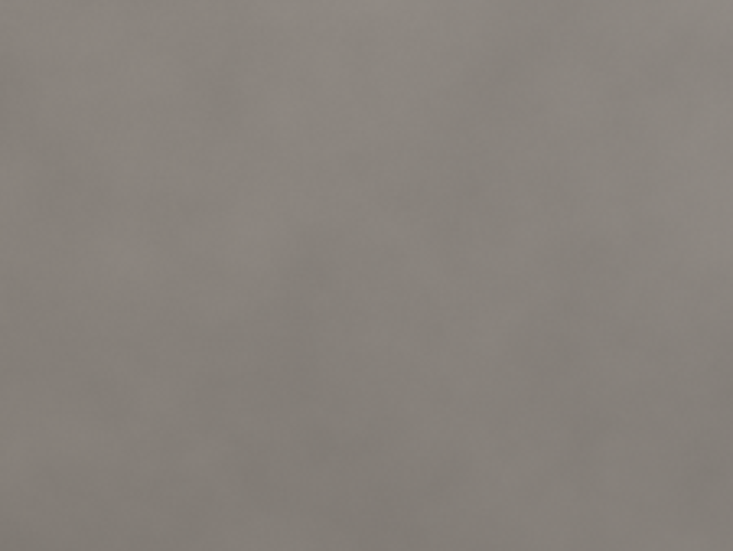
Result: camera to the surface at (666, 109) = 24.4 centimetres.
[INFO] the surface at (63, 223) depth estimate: 25.1 centimetres.
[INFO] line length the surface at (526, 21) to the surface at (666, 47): 3.1 centimetres.
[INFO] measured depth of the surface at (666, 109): 24.4 centimetres.
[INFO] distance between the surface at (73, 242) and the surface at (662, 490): 15.4 centimetres.
